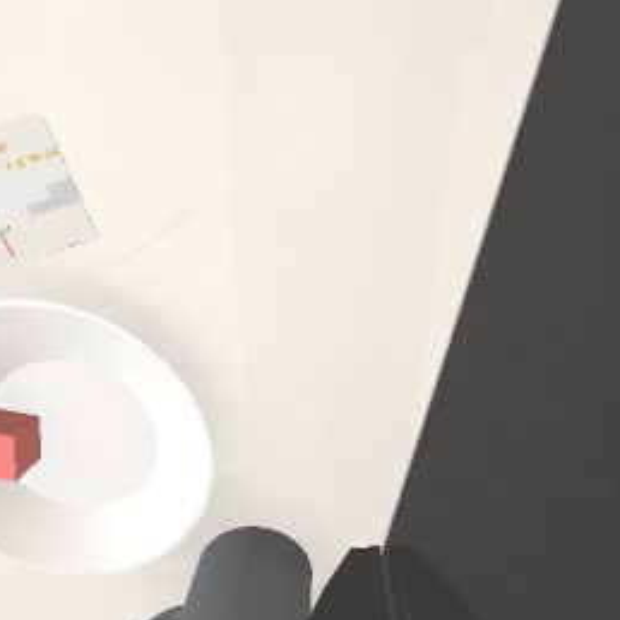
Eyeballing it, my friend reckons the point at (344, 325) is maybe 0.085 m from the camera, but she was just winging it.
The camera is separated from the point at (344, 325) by 0.282 m.
